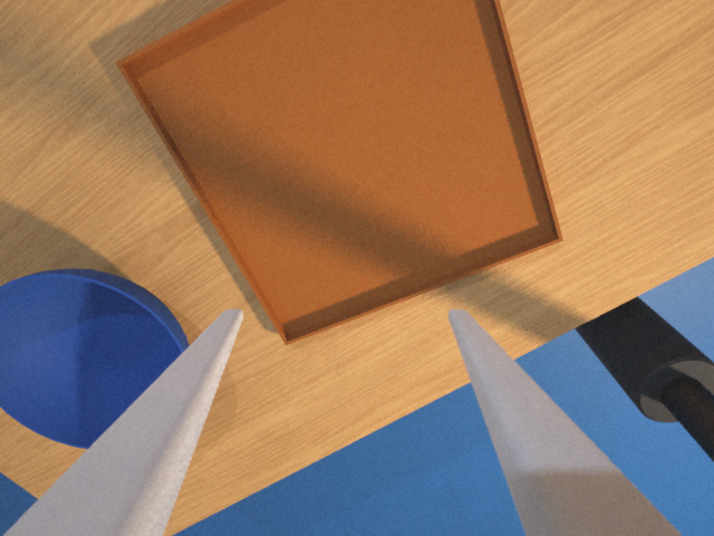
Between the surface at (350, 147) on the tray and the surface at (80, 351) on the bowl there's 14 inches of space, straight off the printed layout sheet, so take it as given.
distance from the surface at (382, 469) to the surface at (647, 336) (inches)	42.4
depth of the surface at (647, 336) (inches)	20.5
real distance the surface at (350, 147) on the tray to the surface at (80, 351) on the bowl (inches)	14
